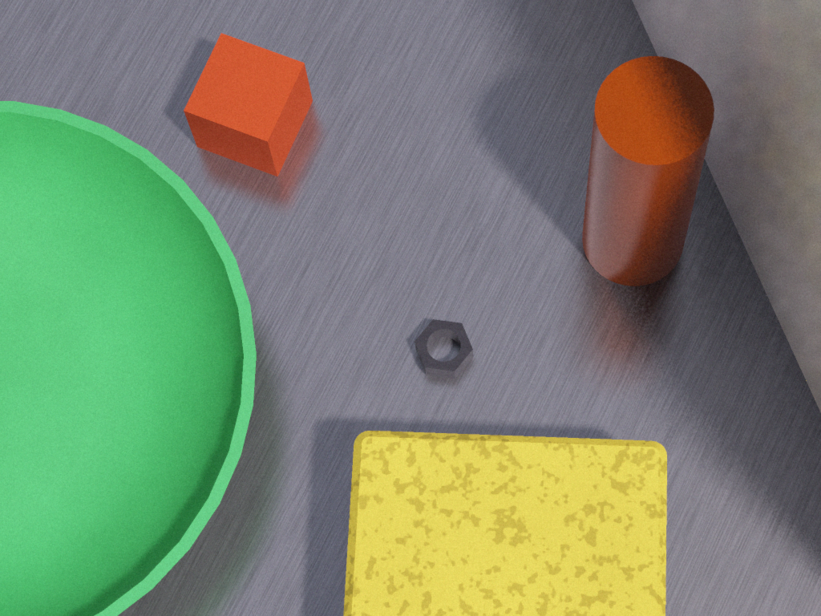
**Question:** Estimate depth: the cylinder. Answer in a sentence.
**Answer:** The z-distance from the camera to the cylinder is 44.2 cm.

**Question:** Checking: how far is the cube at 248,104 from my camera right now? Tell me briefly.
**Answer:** The depth at the cube at 248,104 is 51.2 cm.

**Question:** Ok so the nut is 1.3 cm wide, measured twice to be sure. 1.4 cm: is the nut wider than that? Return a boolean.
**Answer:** False

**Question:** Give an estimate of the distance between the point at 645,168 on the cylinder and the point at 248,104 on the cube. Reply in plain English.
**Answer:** Straight-line distance, the point at 645,168 on the cylinder to the point at 248,104 on the cube: 11.8 cm.

